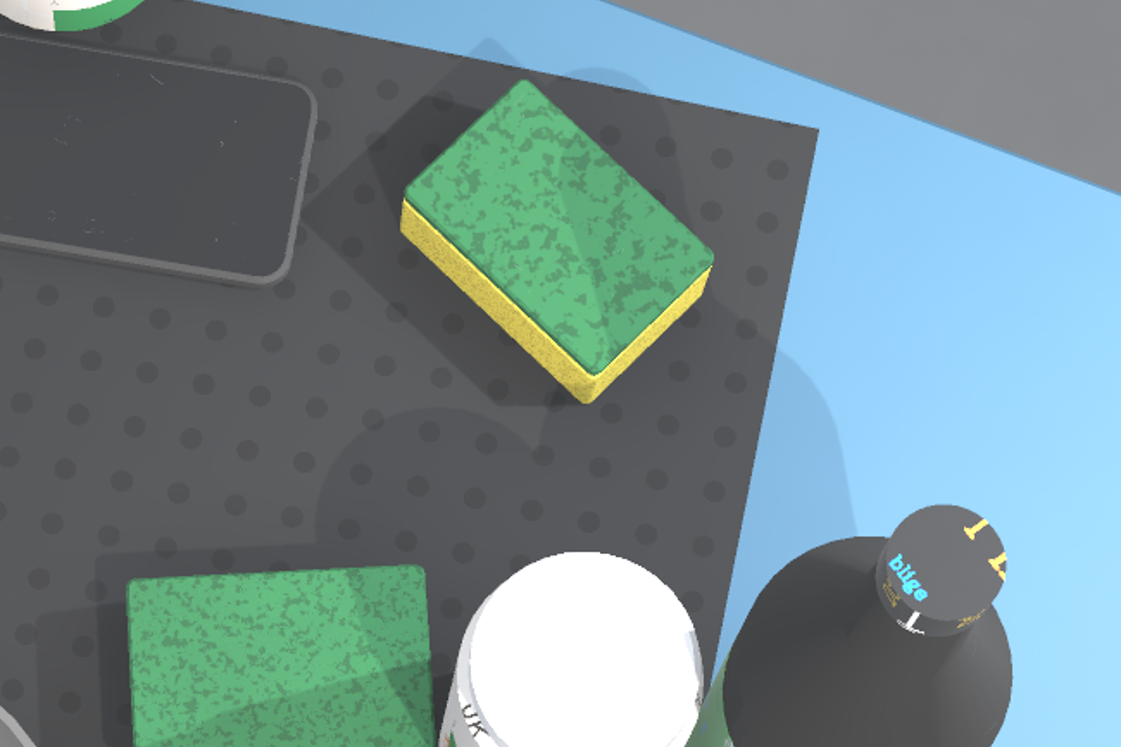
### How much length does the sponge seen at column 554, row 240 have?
9.1 cm.

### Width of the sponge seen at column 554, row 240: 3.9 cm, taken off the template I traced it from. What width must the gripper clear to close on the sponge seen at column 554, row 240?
3.9 cm.

